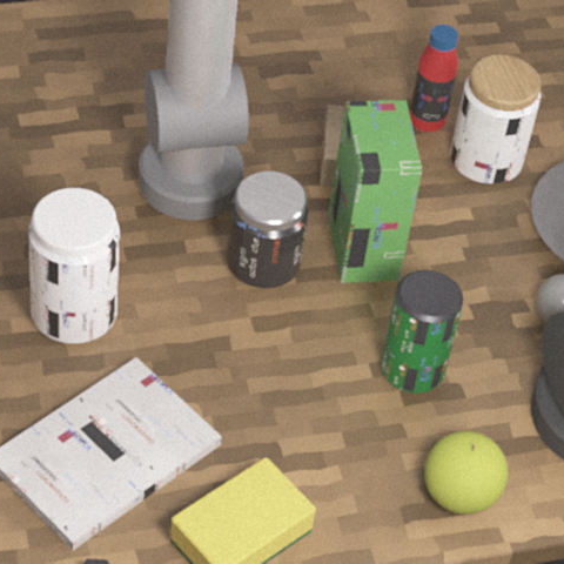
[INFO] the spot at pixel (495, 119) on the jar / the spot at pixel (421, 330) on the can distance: 0.31 m
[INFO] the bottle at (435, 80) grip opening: 0.04 m
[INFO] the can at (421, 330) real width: 0.06 m
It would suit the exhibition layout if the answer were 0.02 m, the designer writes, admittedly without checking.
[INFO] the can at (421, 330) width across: 0.06 m
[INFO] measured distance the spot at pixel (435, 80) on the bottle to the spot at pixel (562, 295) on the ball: 0.3 m
